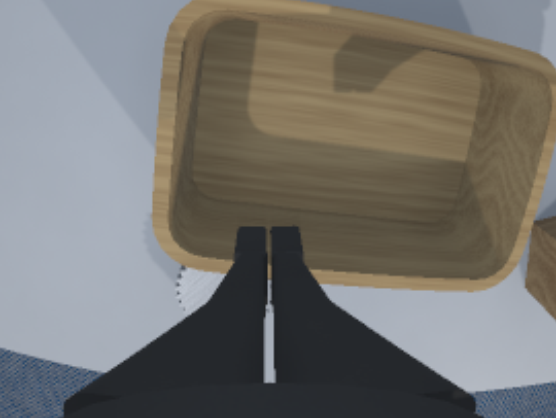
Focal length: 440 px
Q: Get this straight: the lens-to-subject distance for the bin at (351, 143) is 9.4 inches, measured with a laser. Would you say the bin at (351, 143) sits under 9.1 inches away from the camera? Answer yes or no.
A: No.
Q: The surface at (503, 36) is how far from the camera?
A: It's 8.7 inches away.
